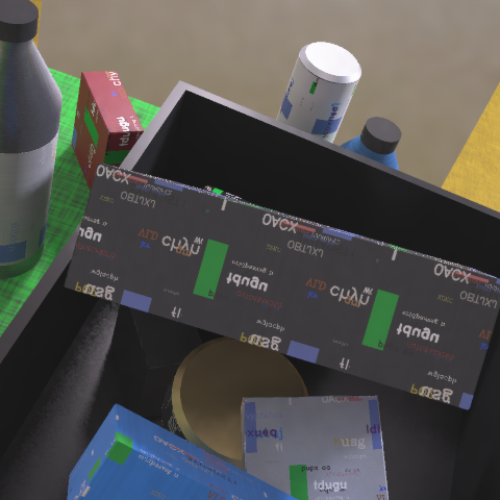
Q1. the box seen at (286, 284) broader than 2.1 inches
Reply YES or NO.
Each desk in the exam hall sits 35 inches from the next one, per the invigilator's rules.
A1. YES

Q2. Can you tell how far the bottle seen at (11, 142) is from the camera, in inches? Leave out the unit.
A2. 20.8

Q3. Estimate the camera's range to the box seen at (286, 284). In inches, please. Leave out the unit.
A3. 16.5

